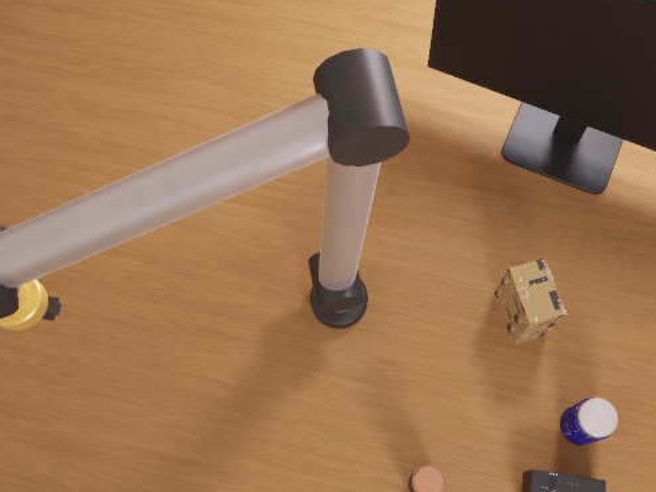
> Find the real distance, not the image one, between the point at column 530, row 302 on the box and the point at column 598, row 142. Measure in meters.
I'd say 0.452 m.
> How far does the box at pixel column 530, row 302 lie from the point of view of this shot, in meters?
Maybe 1.217 m.
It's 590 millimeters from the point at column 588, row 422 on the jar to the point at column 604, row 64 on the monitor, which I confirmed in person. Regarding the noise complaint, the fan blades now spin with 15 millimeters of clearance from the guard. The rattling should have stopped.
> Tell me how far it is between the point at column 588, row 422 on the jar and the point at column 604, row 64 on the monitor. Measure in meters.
I get 0.59 m.
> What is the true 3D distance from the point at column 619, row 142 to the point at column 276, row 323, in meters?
0.779 m
